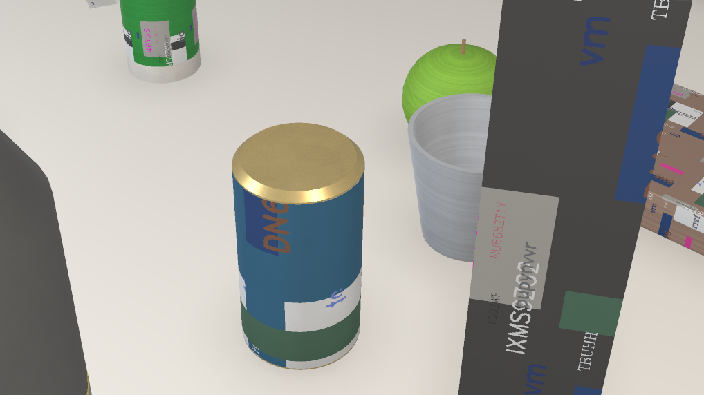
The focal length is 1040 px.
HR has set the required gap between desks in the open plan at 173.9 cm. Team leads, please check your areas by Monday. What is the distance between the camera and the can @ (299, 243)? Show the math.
True span ≈ 6.3 cm
Opposite edges: (237, 246), (362, 246)
Span in pixels = 362 - 237 = 125 px
Distance = focal length × true span / span in pixels = 1040 × 6.3 / 125 = 52.4 cm
